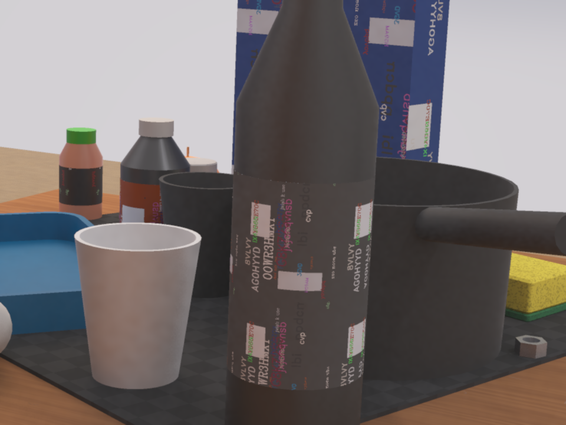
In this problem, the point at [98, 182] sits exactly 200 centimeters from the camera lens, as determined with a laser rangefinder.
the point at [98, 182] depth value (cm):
200
